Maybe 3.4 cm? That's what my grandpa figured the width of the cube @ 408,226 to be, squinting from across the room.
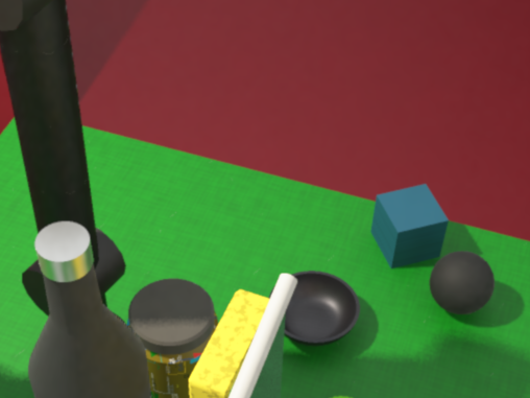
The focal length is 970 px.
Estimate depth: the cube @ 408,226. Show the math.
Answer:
Actual size: about 7.4 cm
Endpoints: (372, 234), (445, 216)
Size in pixels = sqrt((445 - 372)^2 + (234 - 216)^2) = 75 px
Distance = focal length * actual size / size in pixels = 970 * 7.4 / 75 = 95.7 cm
